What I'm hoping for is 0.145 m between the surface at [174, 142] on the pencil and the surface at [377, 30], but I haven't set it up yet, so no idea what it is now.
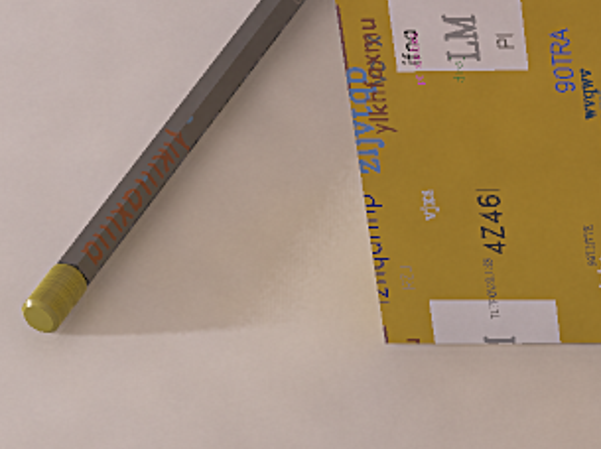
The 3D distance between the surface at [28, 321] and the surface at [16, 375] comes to 0.014 m.
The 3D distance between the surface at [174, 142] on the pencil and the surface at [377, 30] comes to 0.114 m.
